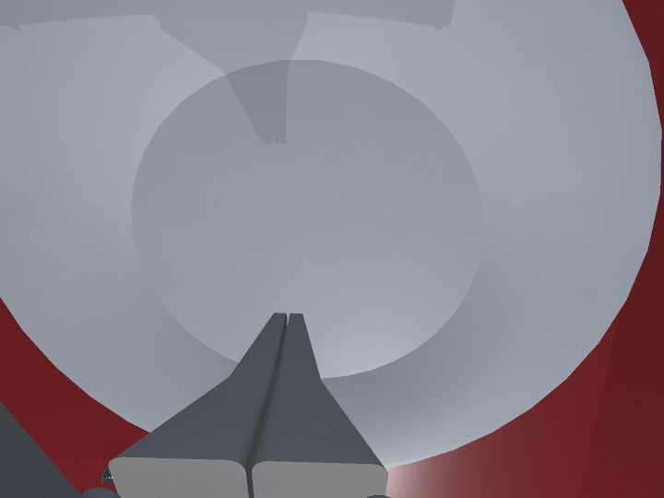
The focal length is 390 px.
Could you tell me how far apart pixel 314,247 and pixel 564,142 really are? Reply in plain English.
It comes to 3.4 in.
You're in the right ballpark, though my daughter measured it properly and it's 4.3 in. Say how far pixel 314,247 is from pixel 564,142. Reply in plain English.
According to the information above, 4.3 in.
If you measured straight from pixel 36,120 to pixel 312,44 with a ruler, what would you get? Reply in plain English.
4.2 in
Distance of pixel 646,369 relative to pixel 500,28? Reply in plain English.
8 in
